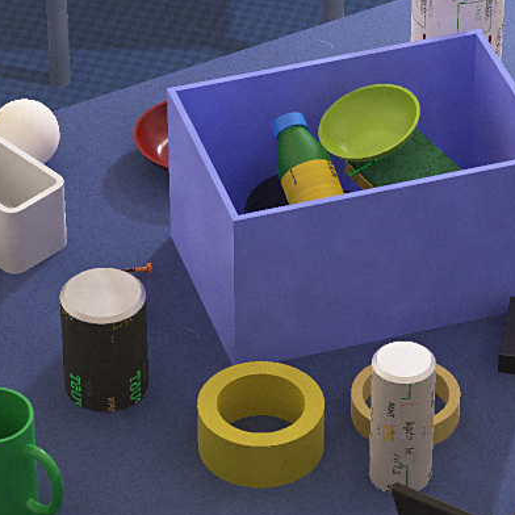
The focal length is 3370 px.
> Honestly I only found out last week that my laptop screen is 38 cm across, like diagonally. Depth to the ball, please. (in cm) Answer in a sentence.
The range from the camera to the ball is 316 cm.
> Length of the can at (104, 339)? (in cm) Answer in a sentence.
The overall length of the can at (104, 339) works out to 13 cm.
